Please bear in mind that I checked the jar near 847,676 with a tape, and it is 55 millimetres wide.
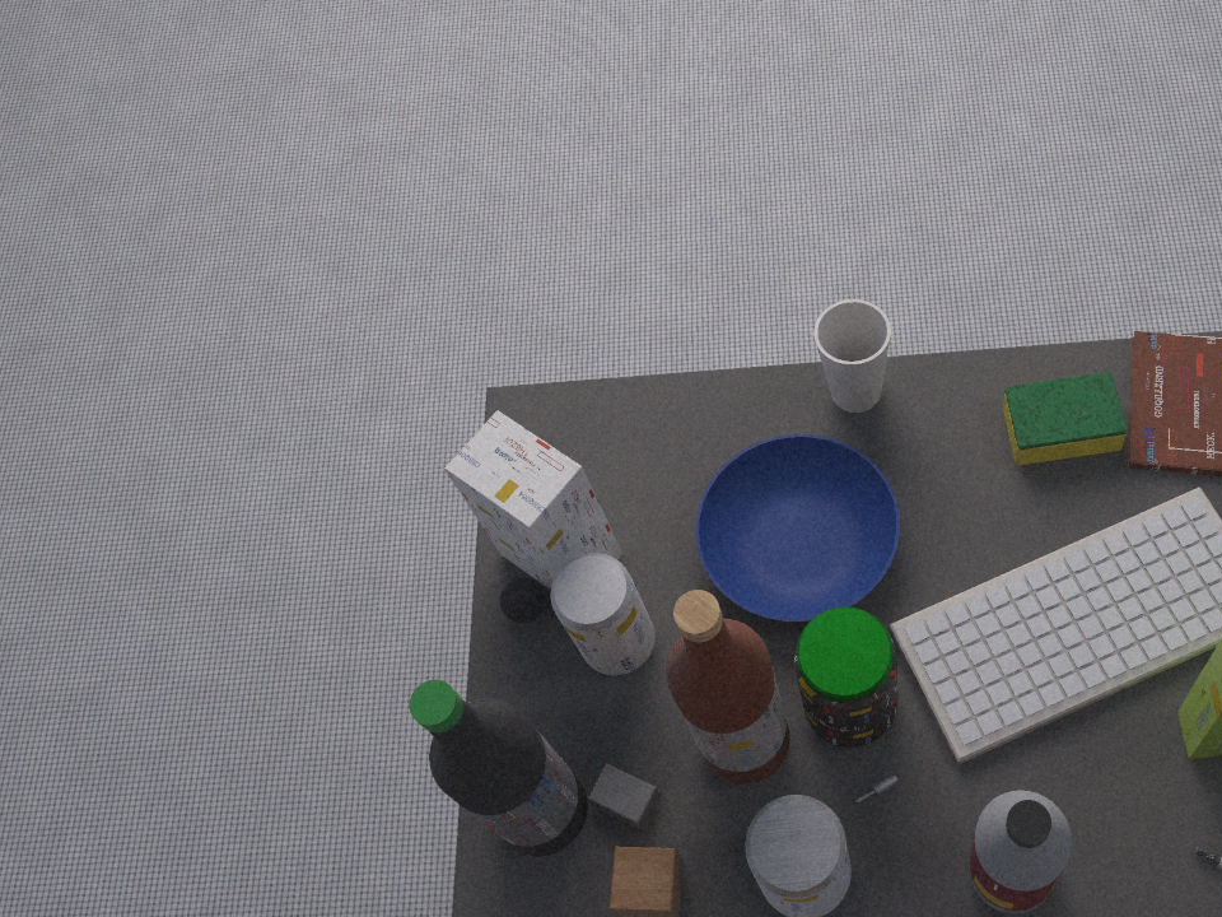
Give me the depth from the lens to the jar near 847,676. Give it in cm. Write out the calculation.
Actual size = 5.5 cm (your figure)
Edge pixels: (797, 676), (896, 676)
Size in pixels = 896 - 797 = 99 px
Focal length ~ 1380 px
Distance from the camera = focal length * actual size / size in pixels = 1380 * 5.5 / 99 = 76.7 cm
